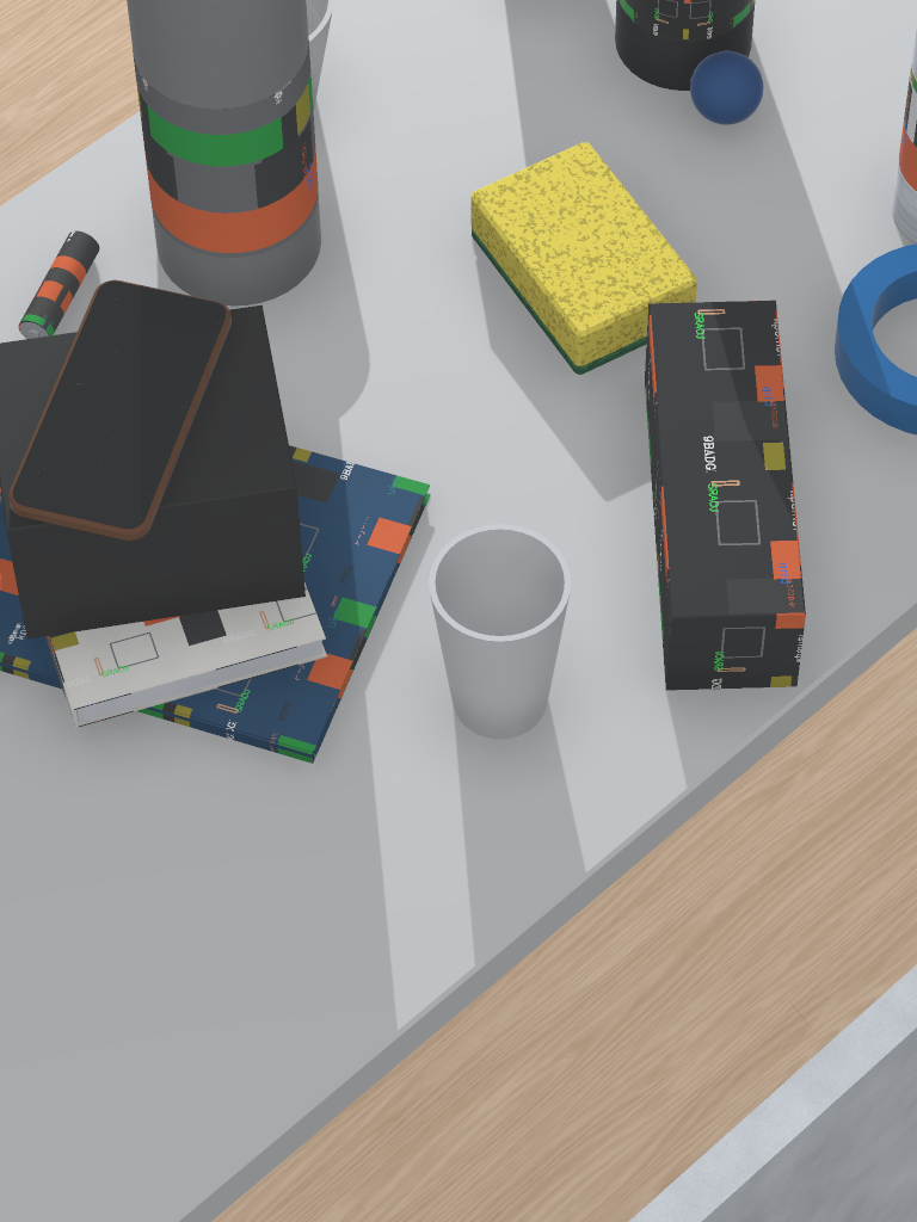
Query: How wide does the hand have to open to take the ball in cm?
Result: 4 centimetres
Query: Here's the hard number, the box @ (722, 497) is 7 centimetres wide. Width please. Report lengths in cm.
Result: 7 centimetres
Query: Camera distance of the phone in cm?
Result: 176 centimetres
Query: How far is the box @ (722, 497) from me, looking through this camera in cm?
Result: 180 centimetres
